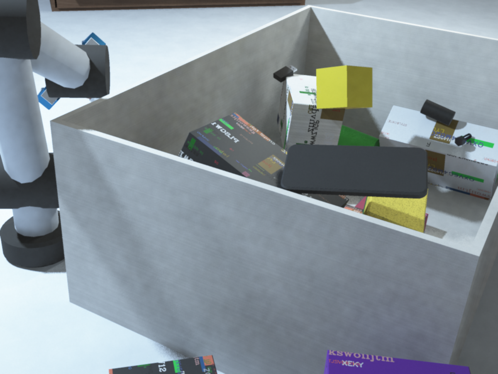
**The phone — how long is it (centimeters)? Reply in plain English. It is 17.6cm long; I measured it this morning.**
17.6cm, going by the figure you gave.

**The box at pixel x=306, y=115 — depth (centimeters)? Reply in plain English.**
The camera is 102cm from the box at pixel x=306, y=115.

